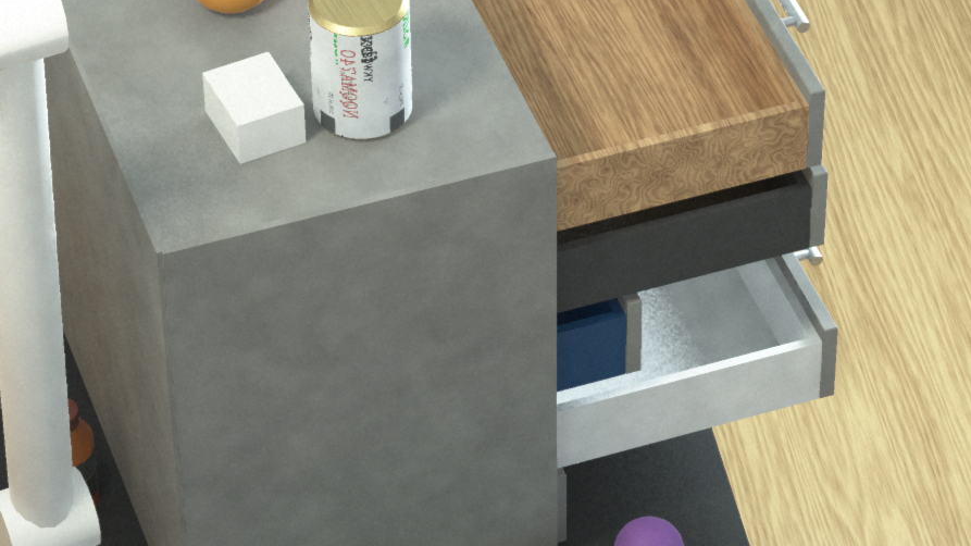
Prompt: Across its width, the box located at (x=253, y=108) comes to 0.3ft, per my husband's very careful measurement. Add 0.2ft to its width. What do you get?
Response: 0.5ft

